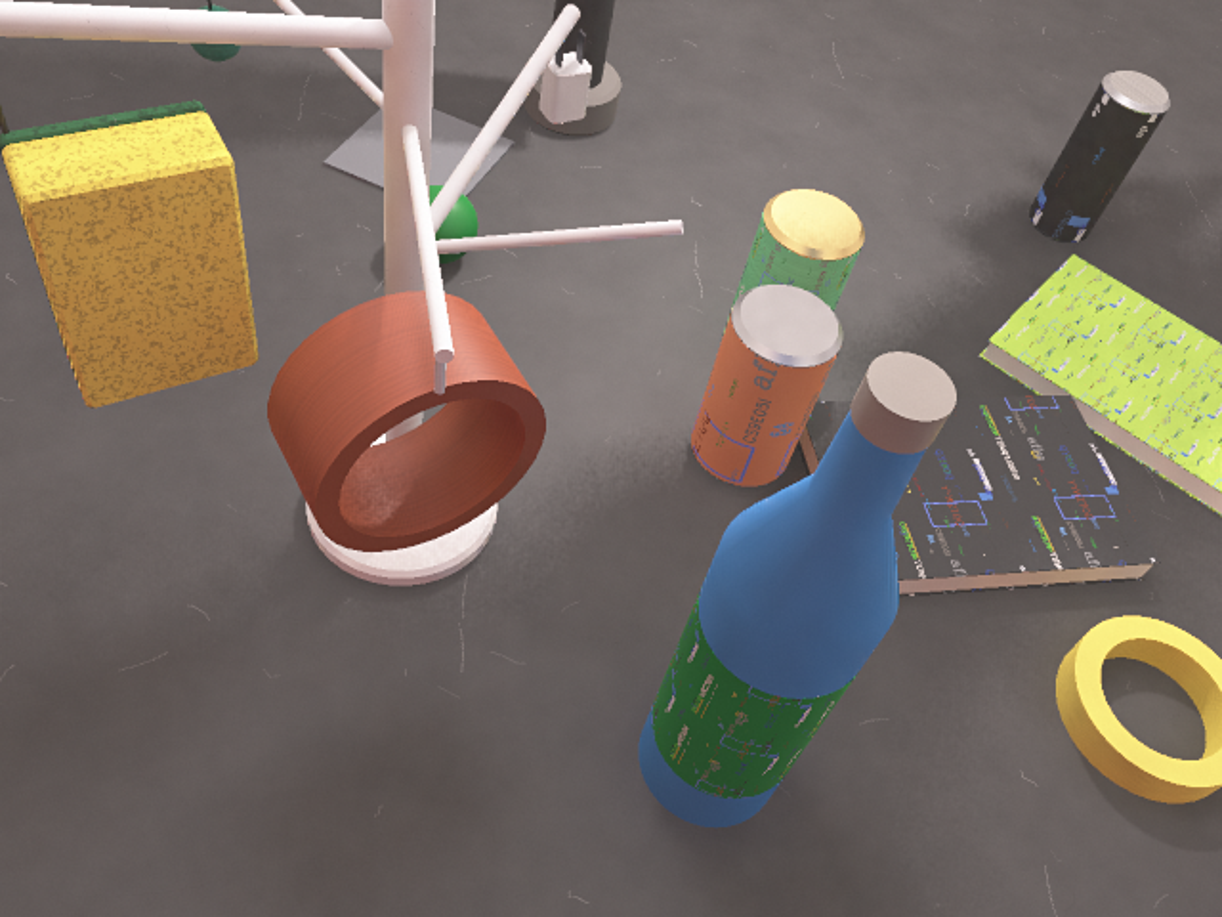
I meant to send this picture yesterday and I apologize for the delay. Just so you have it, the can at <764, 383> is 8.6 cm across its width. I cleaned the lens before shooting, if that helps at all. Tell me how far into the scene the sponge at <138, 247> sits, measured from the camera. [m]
0.533

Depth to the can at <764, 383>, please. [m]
0.866

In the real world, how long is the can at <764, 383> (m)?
0.178

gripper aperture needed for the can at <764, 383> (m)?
0.086

